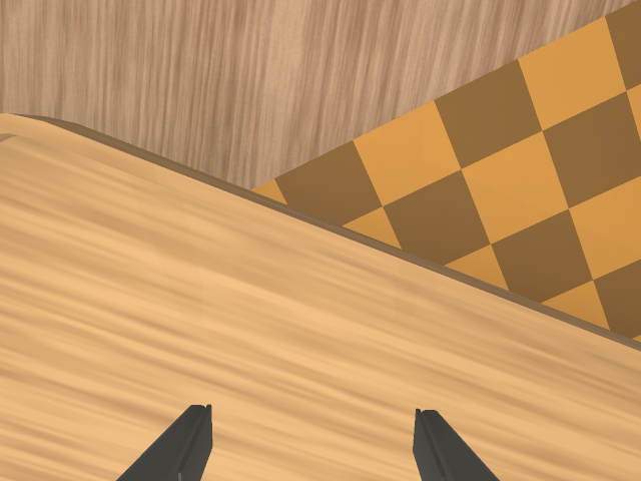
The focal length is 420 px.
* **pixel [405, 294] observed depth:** 5.4 in
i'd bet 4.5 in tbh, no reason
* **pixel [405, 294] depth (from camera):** 5.4 in
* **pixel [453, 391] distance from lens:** 5.8 in
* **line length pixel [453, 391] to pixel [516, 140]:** 3.4 in
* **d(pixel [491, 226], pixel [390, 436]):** 3.2 in
